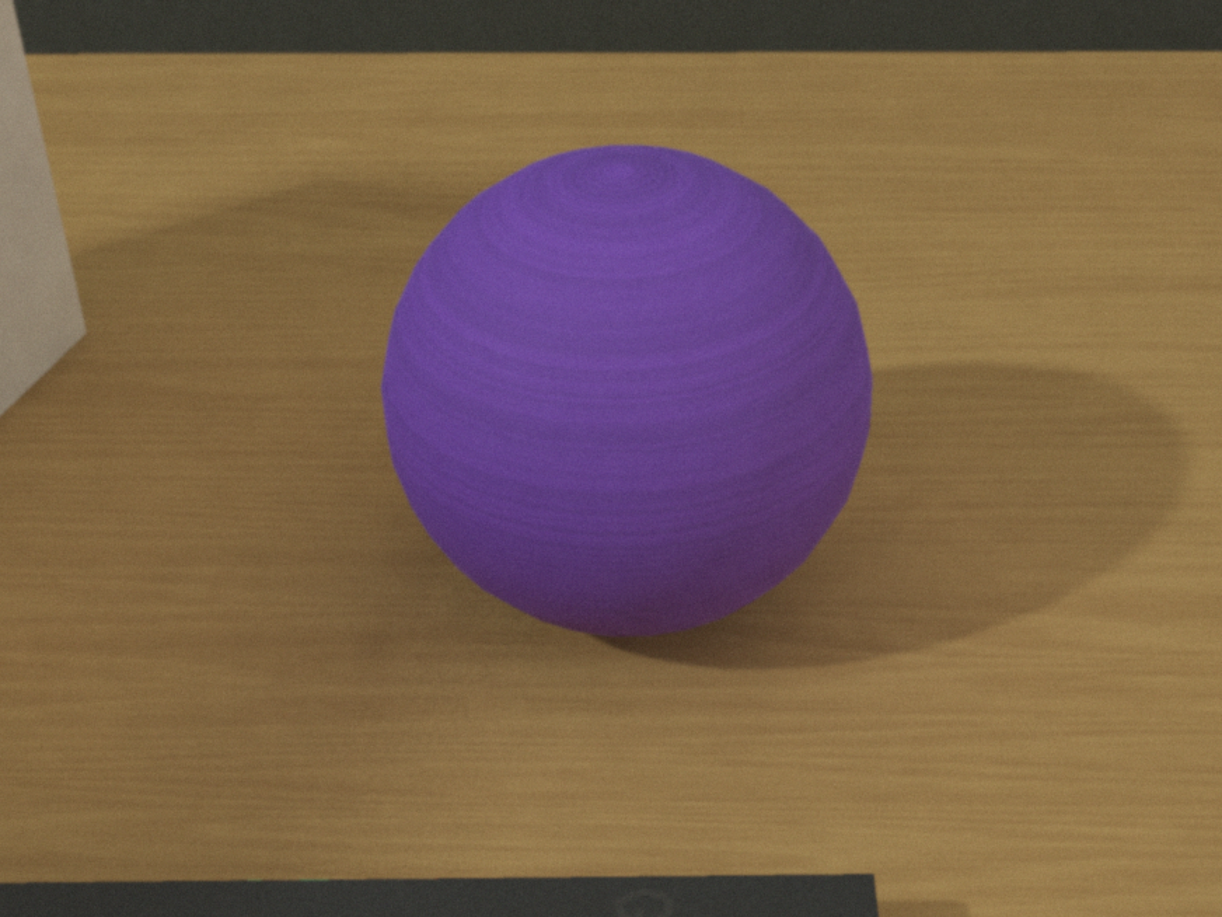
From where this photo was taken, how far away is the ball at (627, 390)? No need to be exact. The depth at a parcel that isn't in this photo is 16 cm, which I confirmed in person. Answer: 24 cm
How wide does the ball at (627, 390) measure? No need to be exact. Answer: 6 cm
